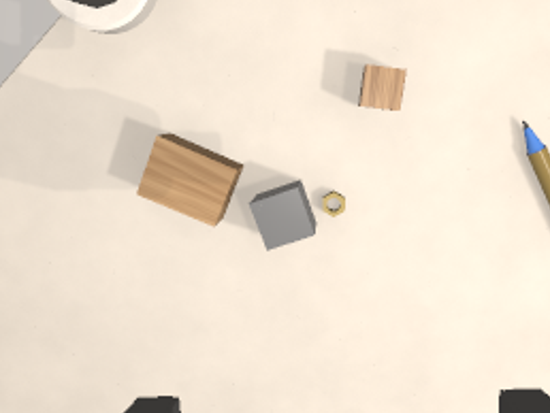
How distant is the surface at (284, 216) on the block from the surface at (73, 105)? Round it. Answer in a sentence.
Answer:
The distance is about 20 cm.
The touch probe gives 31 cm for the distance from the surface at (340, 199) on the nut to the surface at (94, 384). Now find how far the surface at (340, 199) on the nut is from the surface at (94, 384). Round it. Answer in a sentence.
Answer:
That's given as 31 cm.
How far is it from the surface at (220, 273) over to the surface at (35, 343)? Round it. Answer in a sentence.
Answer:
I get 20 cm.
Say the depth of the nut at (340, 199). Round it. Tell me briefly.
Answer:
Depth: 40 cm.
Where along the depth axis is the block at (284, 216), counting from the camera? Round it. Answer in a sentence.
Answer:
The depth is 38 cm.
